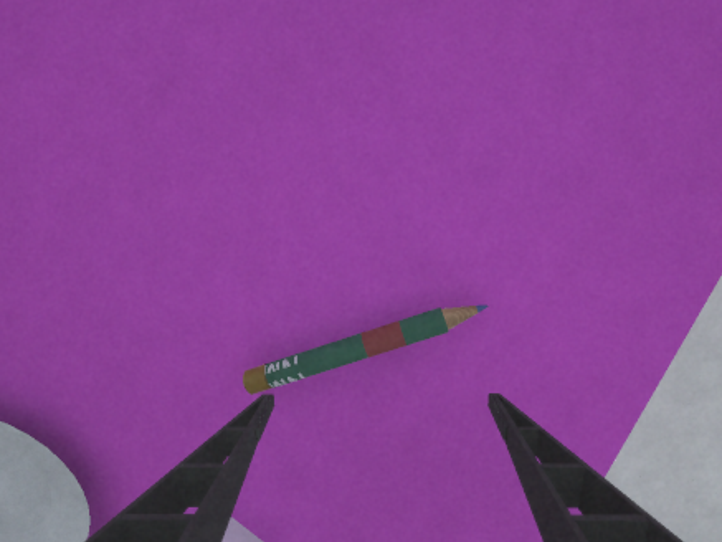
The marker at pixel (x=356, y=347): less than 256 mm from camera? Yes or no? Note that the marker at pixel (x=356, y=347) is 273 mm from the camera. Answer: no
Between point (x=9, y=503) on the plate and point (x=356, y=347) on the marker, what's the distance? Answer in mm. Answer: 325
